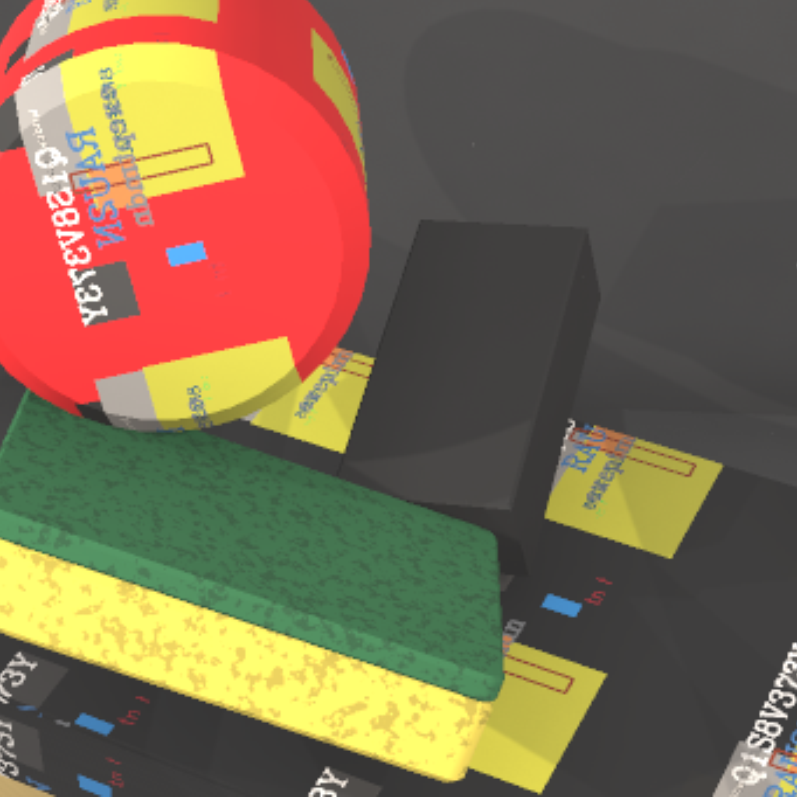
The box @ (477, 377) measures 5 cm across.
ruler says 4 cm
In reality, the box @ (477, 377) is 4 cm wide.
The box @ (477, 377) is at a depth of 48 cm.
